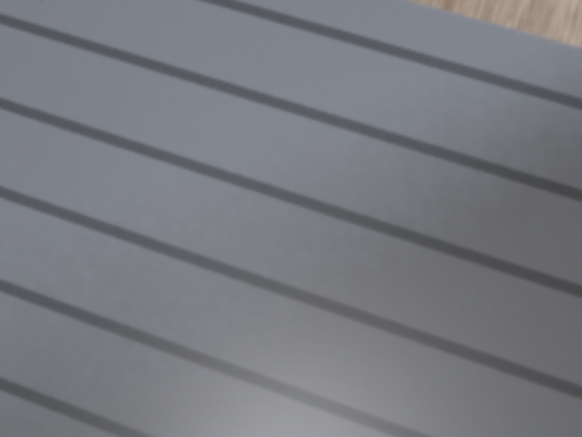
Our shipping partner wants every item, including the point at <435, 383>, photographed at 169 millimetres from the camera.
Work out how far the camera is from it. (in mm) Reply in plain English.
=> The camera sees the point at <435, 383> at a depth of 161 millimetres.
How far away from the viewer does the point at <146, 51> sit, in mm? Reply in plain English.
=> The depth of the point at <146, 51> is 178 millimetres.
